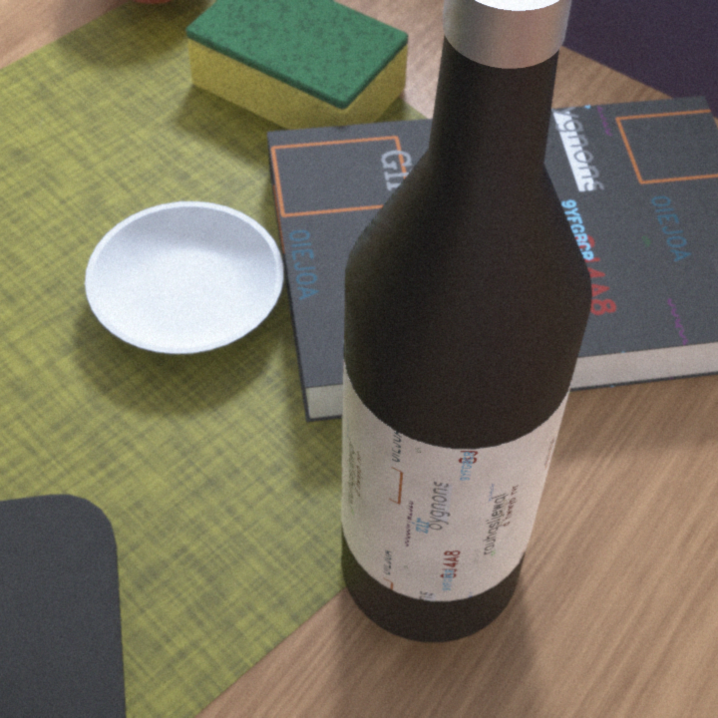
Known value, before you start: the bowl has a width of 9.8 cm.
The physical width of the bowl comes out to 9.8 cm.
